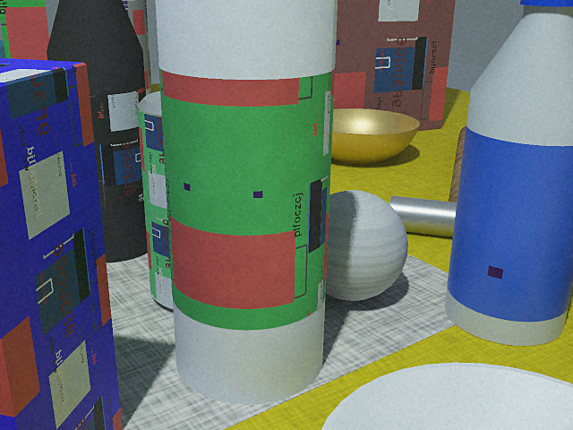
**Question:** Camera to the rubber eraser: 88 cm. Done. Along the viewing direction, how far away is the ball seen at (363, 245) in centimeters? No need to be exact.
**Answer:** 35

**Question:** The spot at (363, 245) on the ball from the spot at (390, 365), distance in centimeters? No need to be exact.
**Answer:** 7

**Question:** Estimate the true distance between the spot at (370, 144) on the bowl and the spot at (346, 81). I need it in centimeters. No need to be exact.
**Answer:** 14

